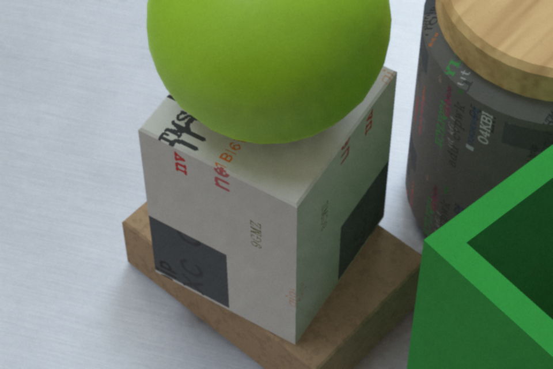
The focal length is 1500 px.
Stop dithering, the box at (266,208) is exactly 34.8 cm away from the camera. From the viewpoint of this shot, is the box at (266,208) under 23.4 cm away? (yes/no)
no
